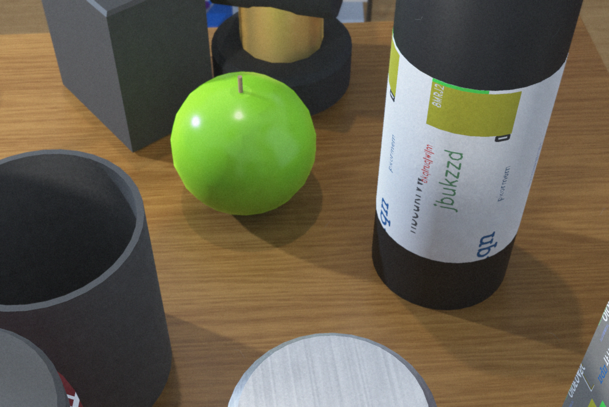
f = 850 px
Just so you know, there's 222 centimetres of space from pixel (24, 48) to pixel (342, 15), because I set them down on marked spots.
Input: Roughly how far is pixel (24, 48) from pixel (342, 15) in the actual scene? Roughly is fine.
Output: 222 centimetres.
